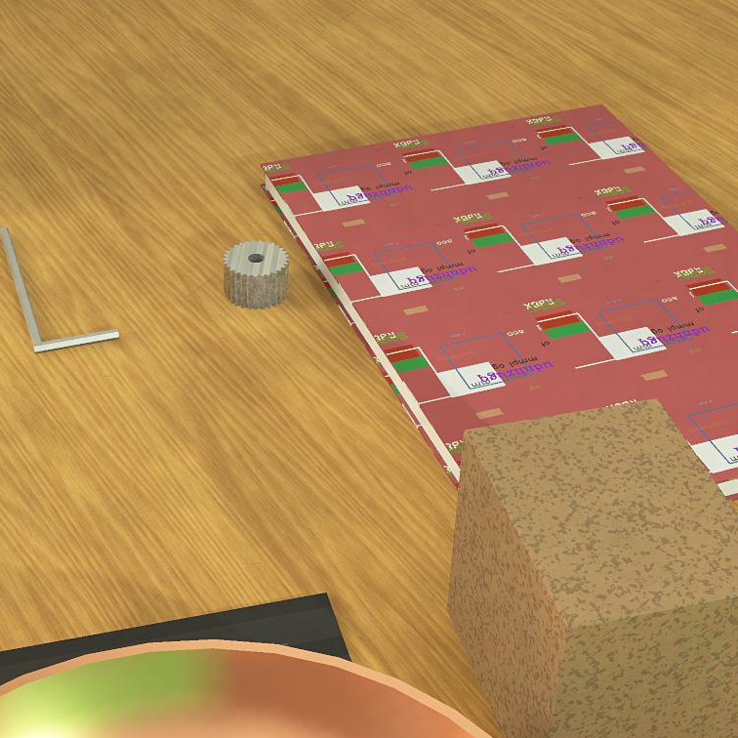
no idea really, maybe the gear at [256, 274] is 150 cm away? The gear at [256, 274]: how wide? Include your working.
Depth ~ 56.3 cm
Edge pixels: (224, 275), (288, 275)
Size in the image = 288 - 224 = 64 px
Focal length ~ 1500 px
Physical size = depth * size in the image / focal length = 56.3 * 64 / 1500 = 2.4 cm
